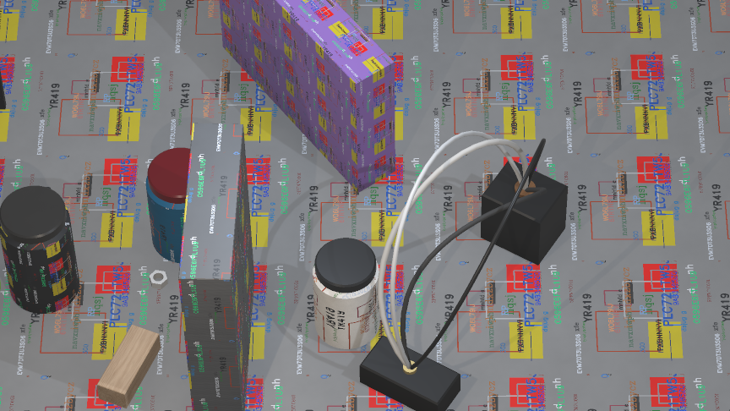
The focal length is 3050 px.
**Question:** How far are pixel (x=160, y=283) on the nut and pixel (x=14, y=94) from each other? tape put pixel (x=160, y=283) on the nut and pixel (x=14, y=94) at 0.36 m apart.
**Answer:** 0.36 m.

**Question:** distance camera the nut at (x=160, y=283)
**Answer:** 3.63 m.

